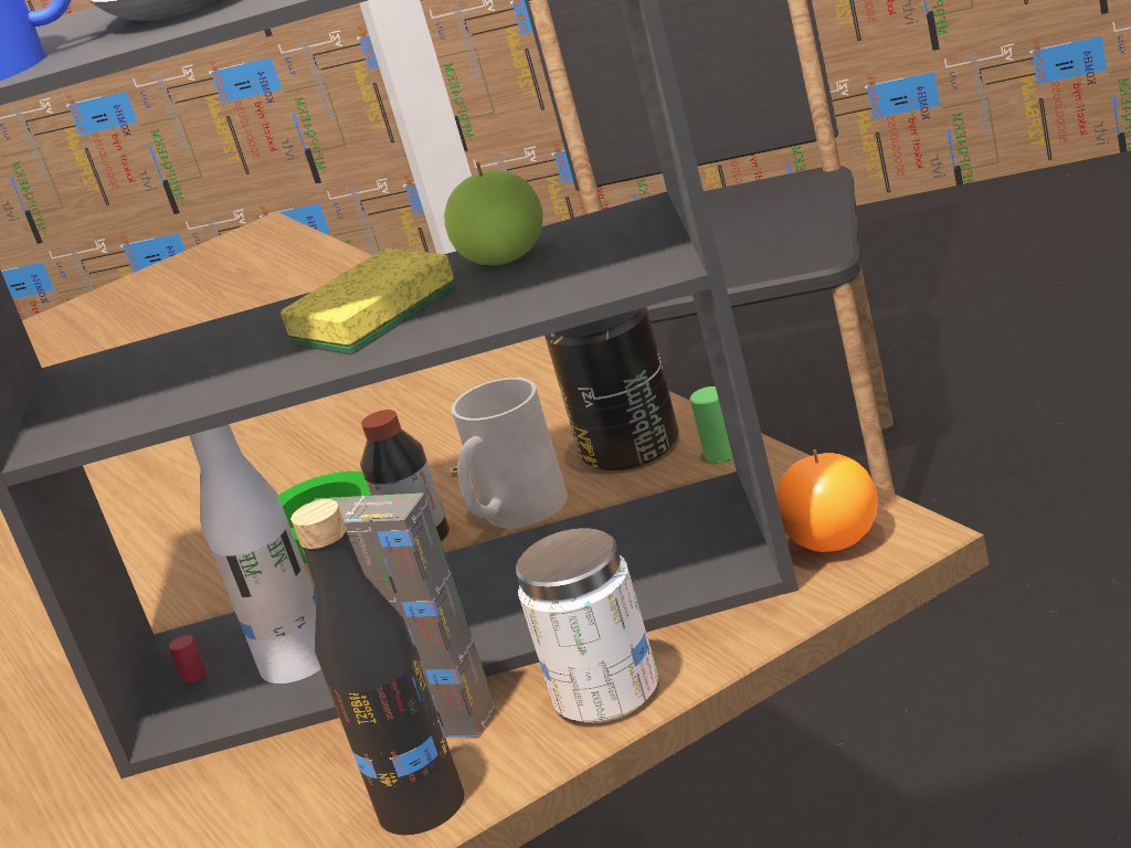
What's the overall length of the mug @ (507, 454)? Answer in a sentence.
It measures roughly 0.12 m.
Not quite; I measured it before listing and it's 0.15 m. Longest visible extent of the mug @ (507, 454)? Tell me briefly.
0.15 m.
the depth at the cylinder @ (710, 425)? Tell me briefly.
1.88 m.
